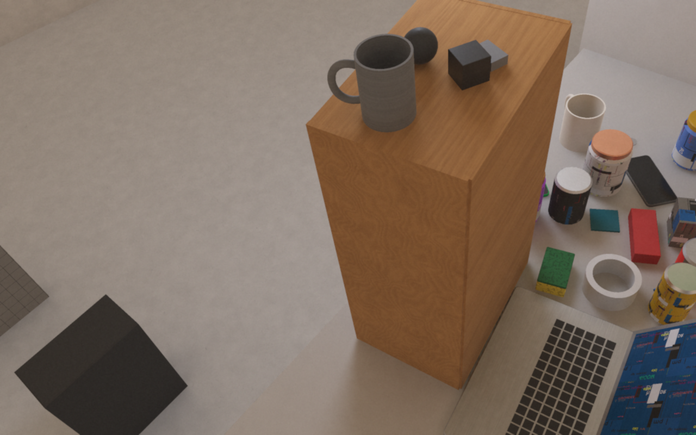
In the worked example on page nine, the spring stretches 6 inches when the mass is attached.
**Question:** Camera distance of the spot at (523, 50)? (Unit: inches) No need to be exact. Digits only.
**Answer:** 32

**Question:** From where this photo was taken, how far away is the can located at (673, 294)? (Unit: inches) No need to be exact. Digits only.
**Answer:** 42

